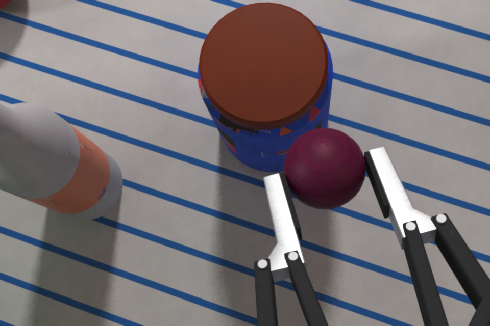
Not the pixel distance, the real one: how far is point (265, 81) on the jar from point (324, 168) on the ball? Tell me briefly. Looks like 10.9 centimetres.
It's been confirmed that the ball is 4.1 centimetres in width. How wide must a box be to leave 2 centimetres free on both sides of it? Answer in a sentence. That would be 8.1 centimetres.
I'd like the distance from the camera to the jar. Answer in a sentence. The depth is 44.9 centimetres.
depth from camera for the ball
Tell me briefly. 35.8 centimetres from the camera.
